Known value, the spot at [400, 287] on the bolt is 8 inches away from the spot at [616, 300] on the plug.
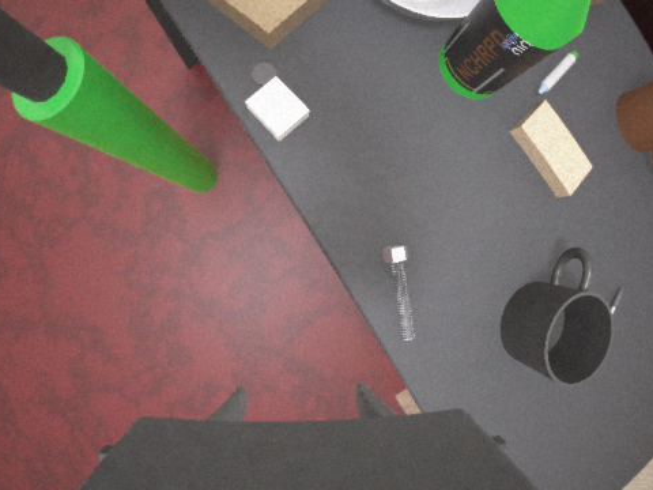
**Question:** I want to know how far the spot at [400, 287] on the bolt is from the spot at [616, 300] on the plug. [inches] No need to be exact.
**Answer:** 8 inches.

